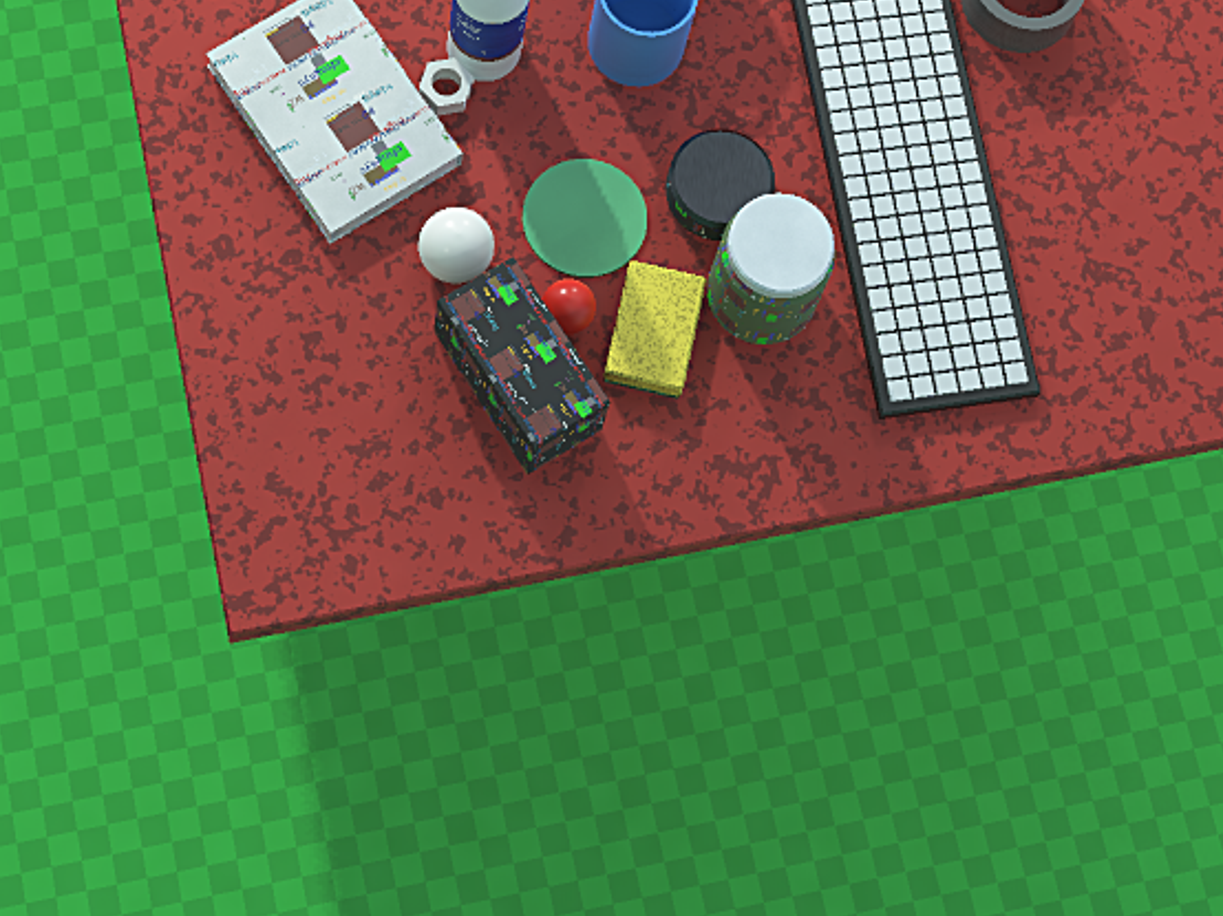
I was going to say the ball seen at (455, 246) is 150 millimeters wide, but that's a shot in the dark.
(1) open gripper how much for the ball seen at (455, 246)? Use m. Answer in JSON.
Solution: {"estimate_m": 0.06}
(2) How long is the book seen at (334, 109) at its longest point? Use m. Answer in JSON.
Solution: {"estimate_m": 0.19}
